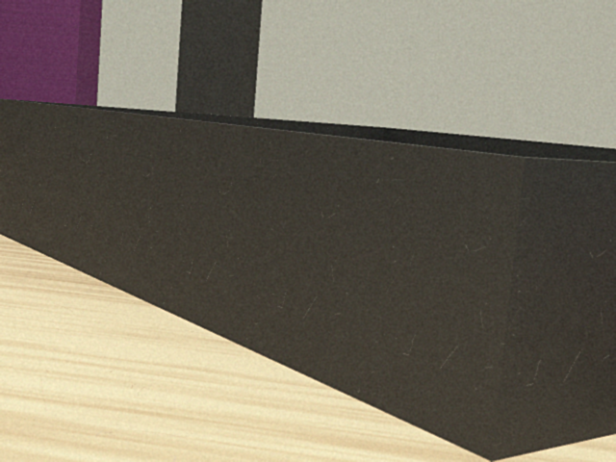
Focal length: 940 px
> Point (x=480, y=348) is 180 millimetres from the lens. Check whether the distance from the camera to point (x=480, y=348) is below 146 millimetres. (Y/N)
N.
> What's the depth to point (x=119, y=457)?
165 millimetres.
